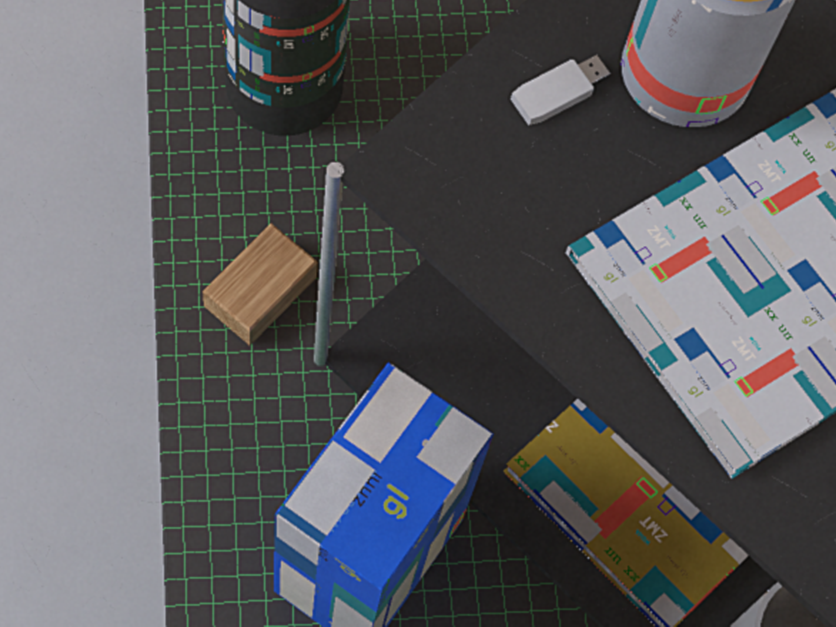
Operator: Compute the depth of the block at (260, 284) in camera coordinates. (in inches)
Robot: 44.7
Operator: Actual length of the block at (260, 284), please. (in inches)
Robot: 2.5
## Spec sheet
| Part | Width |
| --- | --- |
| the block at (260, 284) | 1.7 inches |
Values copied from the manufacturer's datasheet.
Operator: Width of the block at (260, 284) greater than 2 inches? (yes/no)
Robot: no
